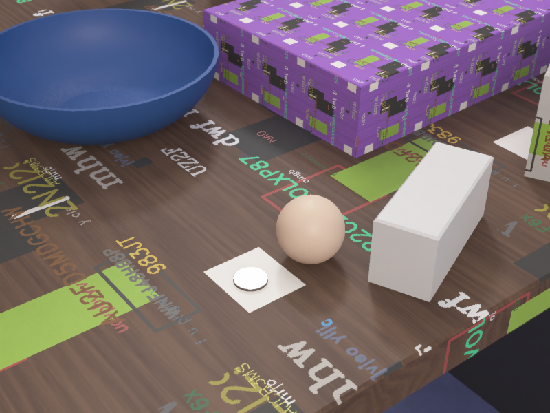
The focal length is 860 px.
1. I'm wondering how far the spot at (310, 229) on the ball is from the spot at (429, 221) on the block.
65 mm
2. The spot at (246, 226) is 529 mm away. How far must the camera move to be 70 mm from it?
459 mm
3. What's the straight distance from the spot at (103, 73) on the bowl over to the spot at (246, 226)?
230 mm
